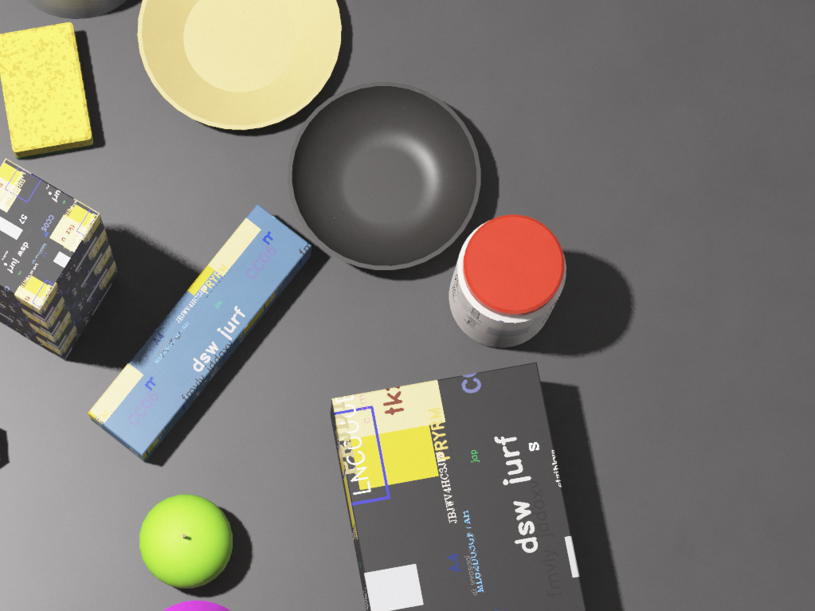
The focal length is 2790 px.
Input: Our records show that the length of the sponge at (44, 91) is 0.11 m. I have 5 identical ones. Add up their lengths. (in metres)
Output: That would be 0.55 m.
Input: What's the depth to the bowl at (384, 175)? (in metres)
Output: The camera is 2.4 m from the bowl at (384, 175).
